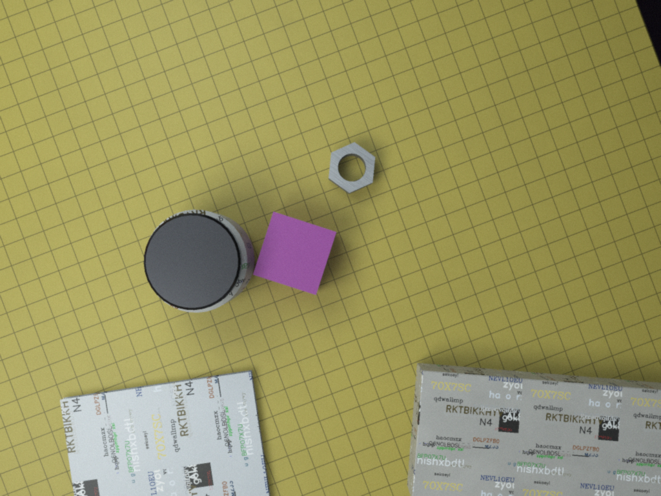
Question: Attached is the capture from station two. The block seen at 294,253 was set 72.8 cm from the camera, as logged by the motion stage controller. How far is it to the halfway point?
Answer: Going by the figure you gave, it's 36.4 cm.

